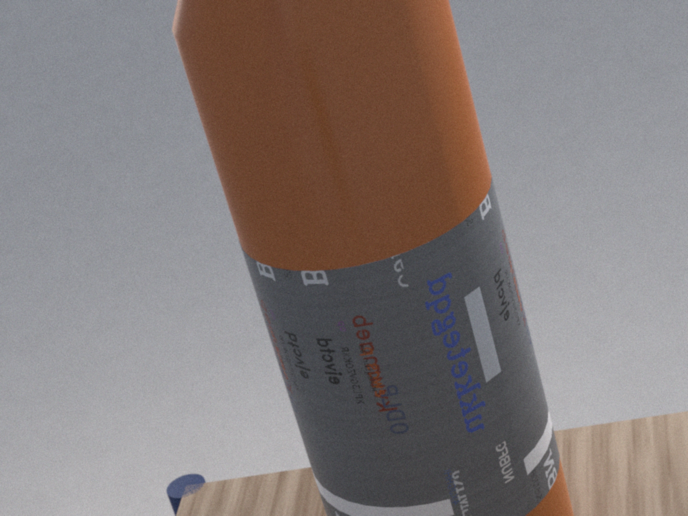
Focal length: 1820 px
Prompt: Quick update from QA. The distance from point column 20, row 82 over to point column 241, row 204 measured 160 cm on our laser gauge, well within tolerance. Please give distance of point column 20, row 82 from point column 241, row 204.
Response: 160 cm

